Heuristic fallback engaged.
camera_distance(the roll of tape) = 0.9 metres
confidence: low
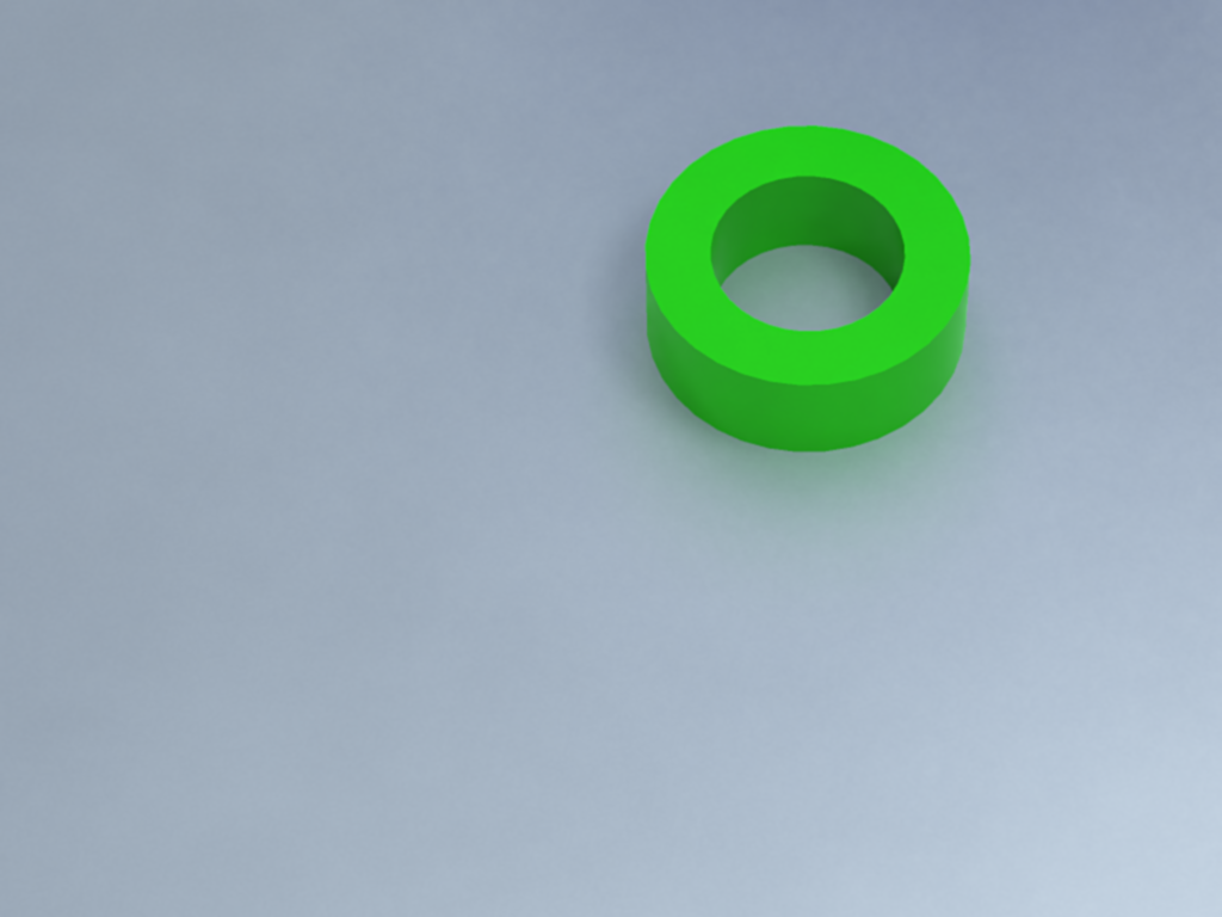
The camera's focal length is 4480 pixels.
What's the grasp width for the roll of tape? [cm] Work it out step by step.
Distance from the camera ≈ 73.3 cm
Edges: (646, 288), (968, 288)
Apparent span = 968 - 646 = 322 px
Real span = distance from the camera × apparent span / focal length = 73.3 × 322 / 4480 = 5.3 cm
